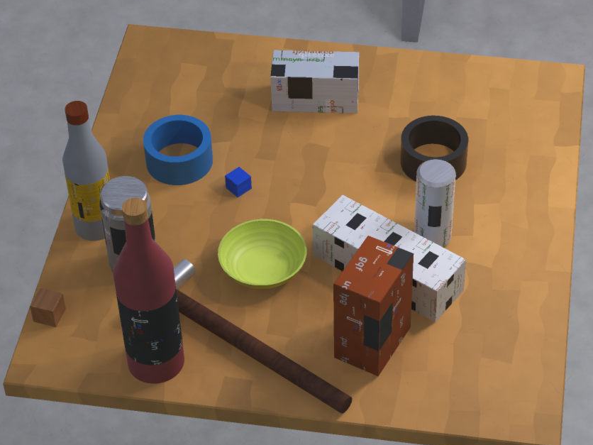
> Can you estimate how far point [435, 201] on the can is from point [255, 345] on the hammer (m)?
0.32 m
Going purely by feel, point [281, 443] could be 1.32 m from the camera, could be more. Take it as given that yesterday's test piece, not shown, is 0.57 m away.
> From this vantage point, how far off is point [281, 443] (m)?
3.22 m
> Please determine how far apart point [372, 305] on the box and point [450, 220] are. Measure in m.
0.27 m
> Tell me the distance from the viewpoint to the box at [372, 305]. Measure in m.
2.08 m
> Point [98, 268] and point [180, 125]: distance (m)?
0.27 m
